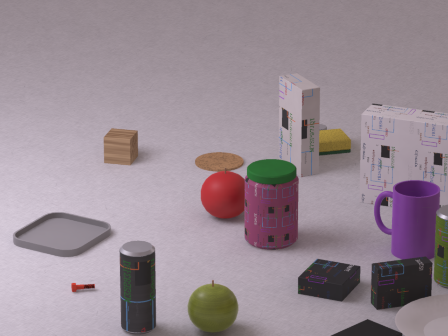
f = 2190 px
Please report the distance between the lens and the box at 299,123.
Around 3.86 metres

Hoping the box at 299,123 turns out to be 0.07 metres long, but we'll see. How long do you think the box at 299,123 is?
Around 0.18 metres

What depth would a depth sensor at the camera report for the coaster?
Around 3.95 metres

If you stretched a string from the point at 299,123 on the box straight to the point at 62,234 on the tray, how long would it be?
Around 0.5 metres

